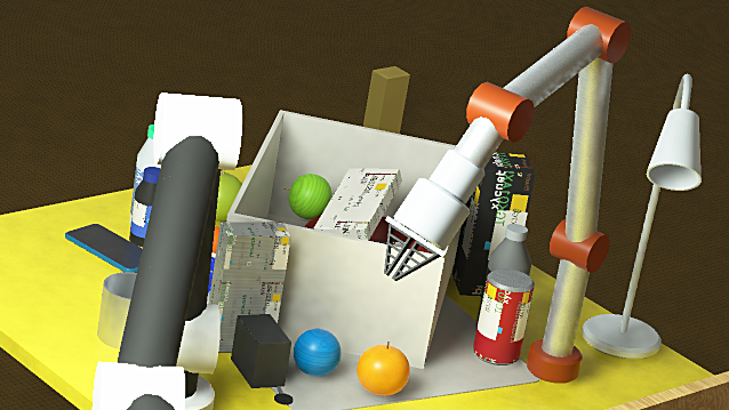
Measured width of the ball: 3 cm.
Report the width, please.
3 cm
